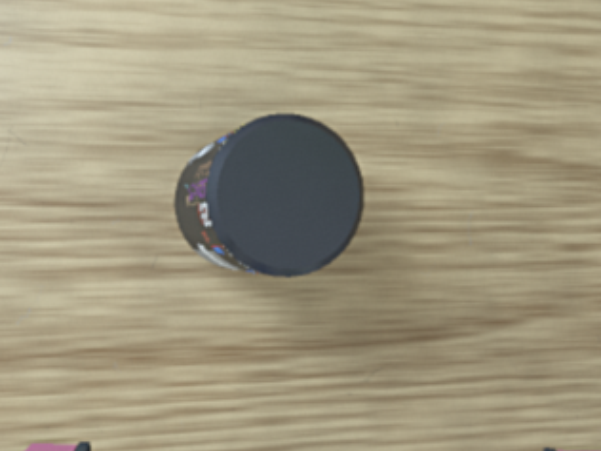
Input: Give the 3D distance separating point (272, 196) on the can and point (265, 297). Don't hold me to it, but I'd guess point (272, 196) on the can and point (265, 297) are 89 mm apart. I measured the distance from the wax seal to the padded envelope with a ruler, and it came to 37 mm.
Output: 124 mm
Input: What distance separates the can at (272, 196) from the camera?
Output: 392 mm
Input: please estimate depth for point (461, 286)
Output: 538 mm
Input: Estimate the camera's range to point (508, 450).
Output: 546 mm
